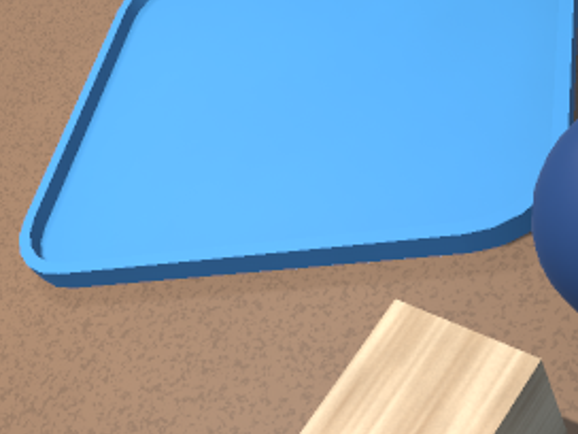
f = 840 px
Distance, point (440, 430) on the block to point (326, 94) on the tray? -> About 19.6 centimetres.
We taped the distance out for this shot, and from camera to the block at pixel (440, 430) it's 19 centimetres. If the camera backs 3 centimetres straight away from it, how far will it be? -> 22 centimetres.
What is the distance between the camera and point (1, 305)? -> About 36 centimetres.
